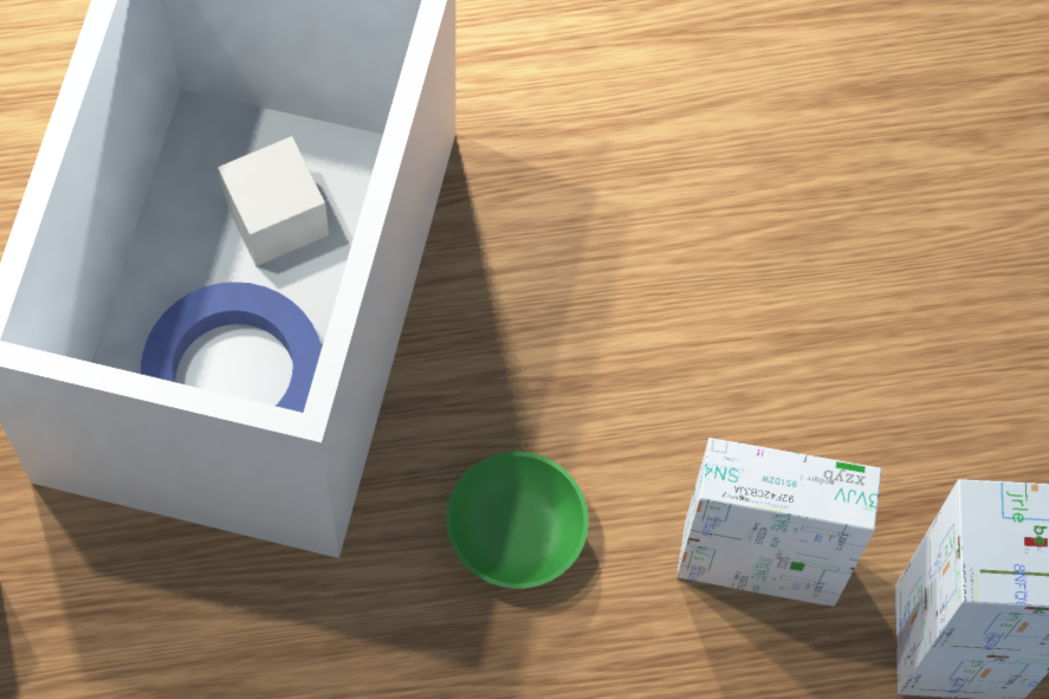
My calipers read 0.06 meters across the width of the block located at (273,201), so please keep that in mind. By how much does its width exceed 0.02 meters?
0.04 meters
